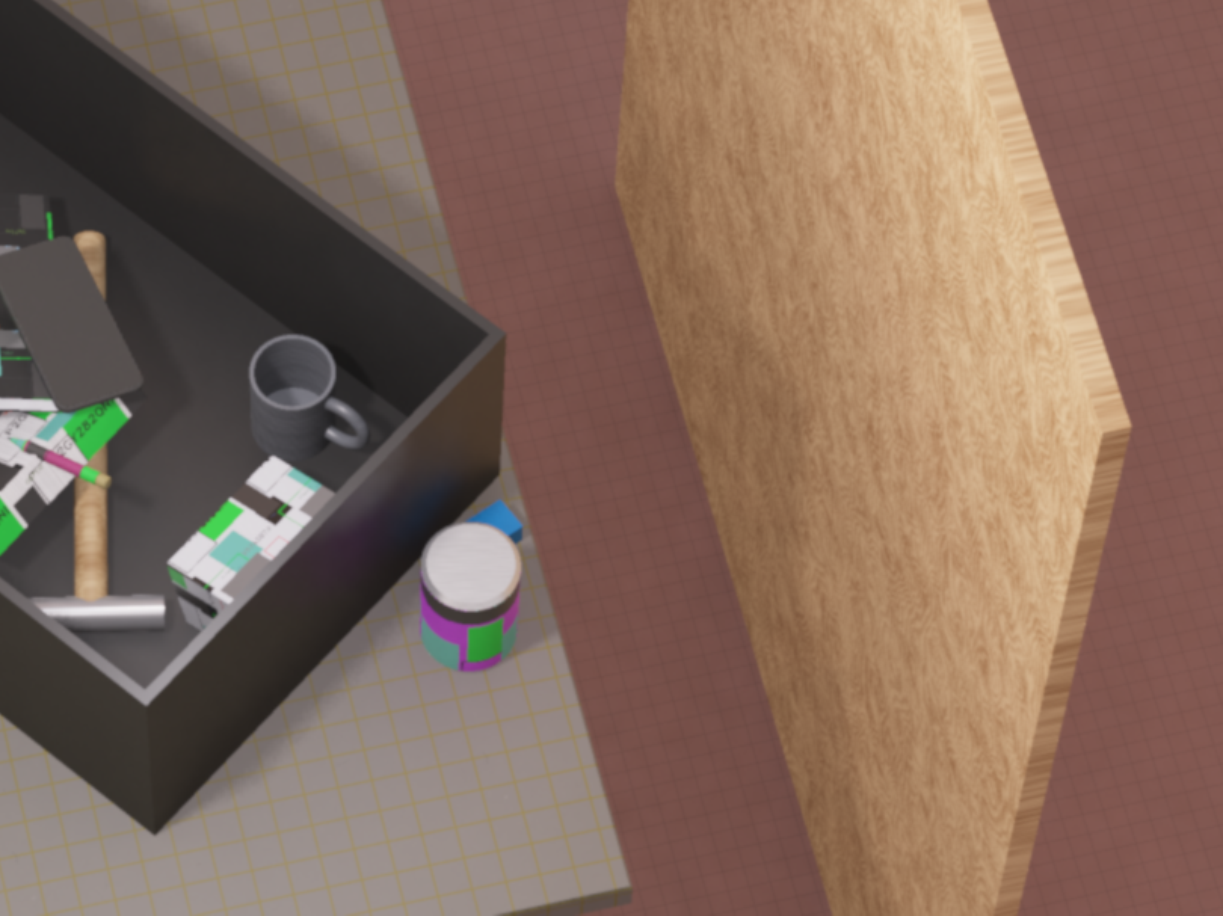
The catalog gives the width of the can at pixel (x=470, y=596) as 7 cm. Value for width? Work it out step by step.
Physical size = 7.0 cm (given)
Answer: 7.0 cm
